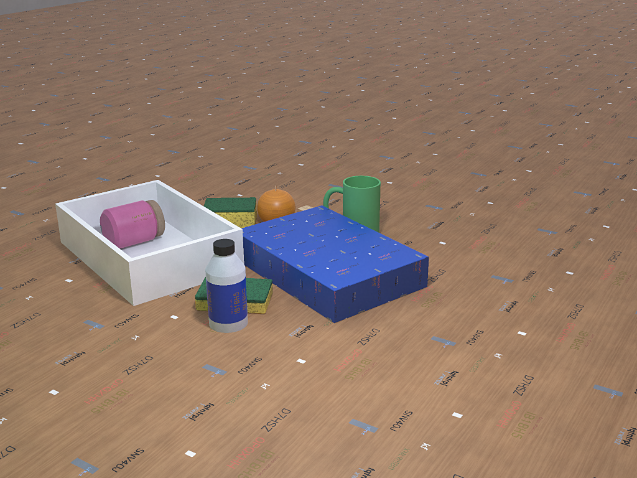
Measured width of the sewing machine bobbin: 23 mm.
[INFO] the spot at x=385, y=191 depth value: 1685 mm.
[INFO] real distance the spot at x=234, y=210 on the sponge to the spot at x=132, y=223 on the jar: 193 mm.
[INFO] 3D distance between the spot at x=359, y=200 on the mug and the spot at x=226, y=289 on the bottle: 371 mm.
